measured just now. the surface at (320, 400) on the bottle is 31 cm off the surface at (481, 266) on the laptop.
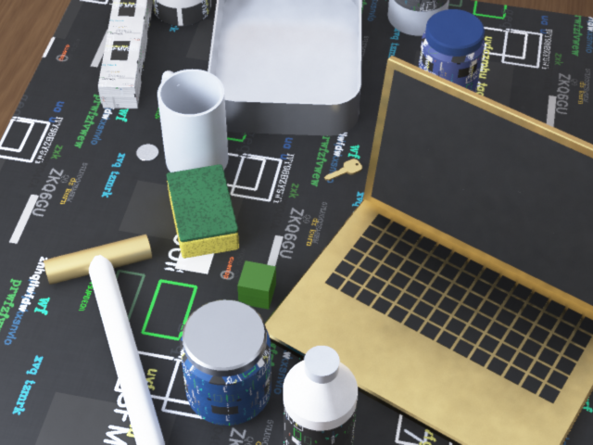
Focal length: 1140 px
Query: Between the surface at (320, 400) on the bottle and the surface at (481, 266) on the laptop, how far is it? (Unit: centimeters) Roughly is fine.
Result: 31 cm.
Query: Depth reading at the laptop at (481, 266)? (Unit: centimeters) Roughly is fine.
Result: 122 cm.
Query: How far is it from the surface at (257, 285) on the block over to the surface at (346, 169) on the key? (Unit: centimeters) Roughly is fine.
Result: 21 cm.
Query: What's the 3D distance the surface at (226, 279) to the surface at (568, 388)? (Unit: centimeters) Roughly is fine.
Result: 37 cm.
